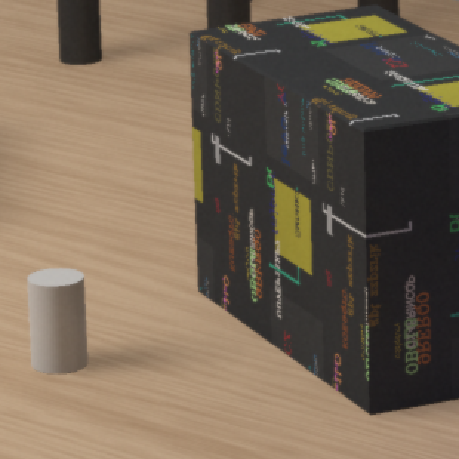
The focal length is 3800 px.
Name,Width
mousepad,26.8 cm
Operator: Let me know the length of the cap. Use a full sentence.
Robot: The true length of the cap, not its pixel size, is 3.1 cm.
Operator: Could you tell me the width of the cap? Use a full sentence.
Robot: The cap has a width of 1.6 cm.
